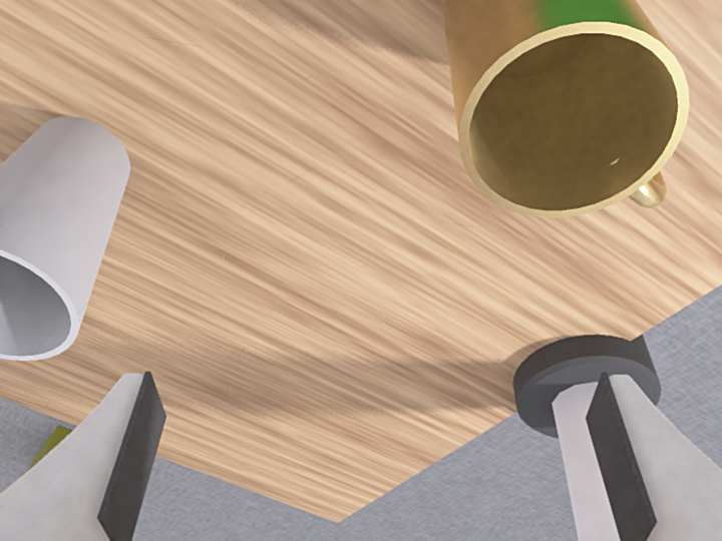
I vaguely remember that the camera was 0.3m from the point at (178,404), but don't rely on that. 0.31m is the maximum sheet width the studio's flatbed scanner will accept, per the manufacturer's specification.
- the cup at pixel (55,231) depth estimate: 0.26m
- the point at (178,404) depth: 0.47m
